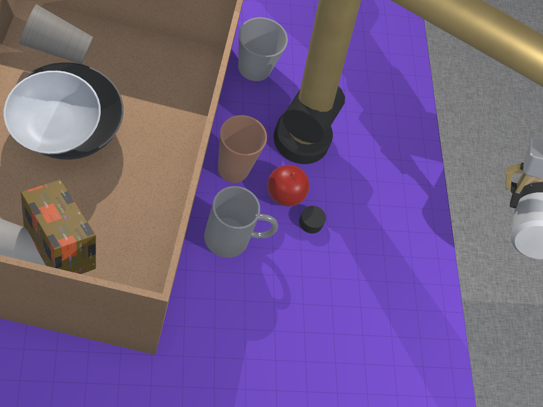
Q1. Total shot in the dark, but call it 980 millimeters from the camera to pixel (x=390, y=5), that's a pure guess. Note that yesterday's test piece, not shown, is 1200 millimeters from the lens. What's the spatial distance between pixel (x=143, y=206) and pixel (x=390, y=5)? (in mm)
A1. I'd say 668 millimeters.

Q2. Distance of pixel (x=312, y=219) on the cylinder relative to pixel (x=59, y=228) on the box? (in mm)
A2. Just about 430 millimeters.

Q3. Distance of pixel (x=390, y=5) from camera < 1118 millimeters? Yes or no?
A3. no

